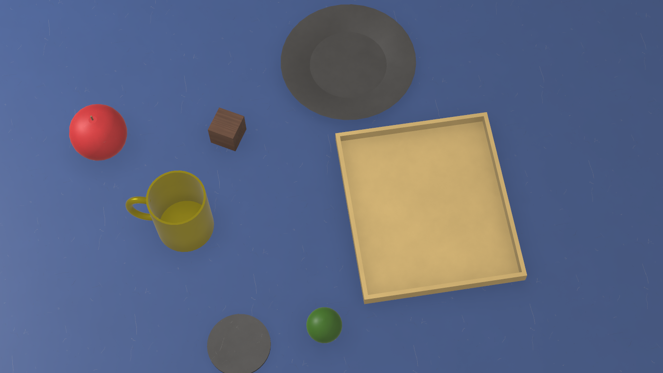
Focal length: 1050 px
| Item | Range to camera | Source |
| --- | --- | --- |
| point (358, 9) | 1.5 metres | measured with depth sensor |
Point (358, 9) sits 1.5 metres from the camera.
